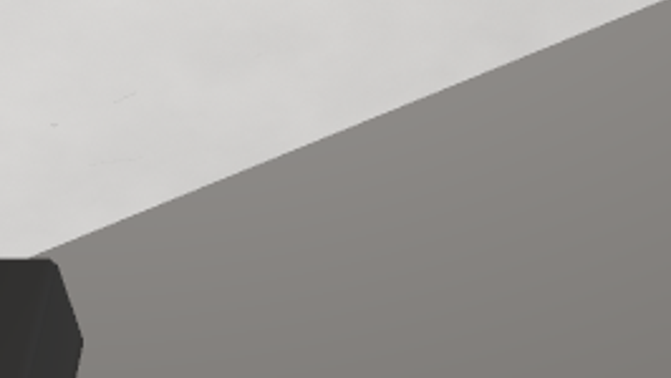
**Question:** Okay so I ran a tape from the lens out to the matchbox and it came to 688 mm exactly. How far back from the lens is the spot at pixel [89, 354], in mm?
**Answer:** 1911 mm

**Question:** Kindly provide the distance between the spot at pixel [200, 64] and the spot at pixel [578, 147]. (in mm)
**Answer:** 1316 mm

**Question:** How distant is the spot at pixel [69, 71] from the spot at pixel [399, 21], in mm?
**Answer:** 121 mm

